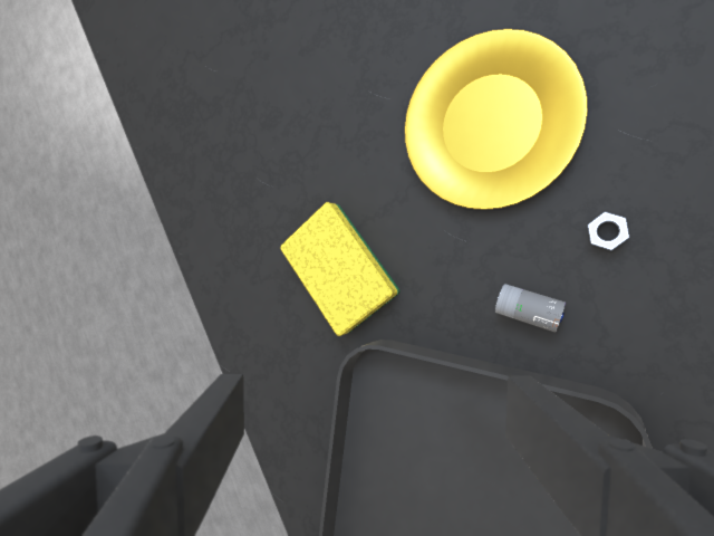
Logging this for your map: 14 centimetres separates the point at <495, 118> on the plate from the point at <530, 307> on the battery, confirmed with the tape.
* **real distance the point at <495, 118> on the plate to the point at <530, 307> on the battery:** 14 centimetres
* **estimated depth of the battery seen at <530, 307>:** 32 centimetres
